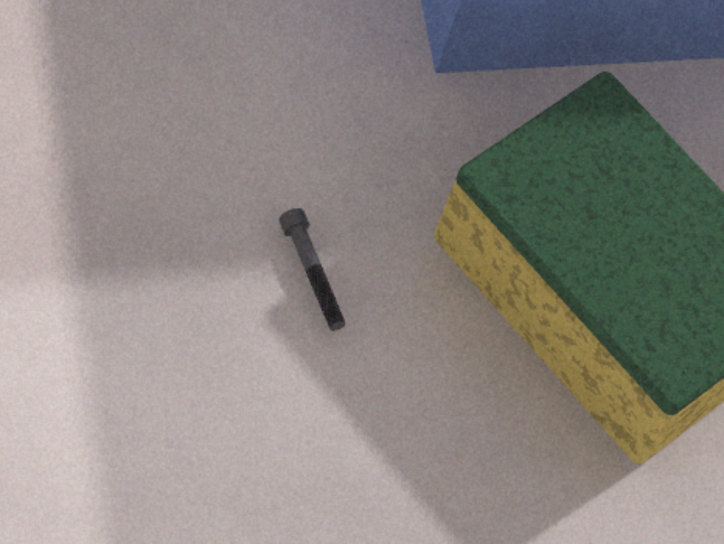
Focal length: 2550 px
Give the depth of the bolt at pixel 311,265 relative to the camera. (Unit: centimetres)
70.6 cm.
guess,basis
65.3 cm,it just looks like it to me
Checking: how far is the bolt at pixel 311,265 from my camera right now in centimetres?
70.6 cm.
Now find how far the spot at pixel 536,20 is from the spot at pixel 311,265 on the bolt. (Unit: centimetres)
9.8 cm.
